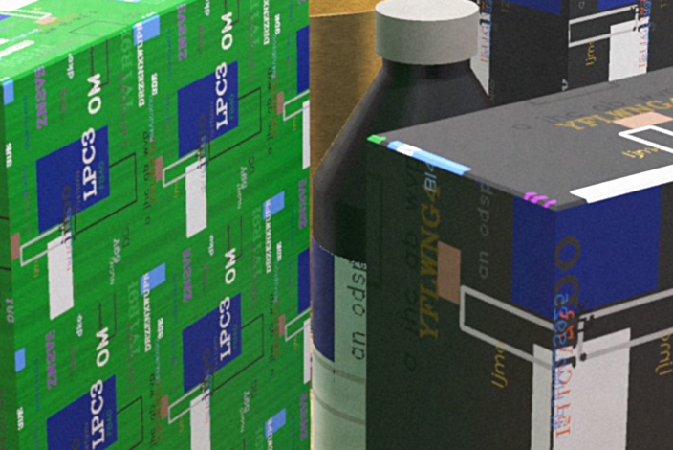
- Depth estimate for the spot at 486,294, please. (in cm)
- 57.3 centimeters
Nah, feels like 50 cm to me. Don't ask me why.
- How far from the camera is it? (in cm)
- 57.3 centimeters
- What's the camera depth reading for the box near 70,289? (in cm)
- 61.6 centimeters
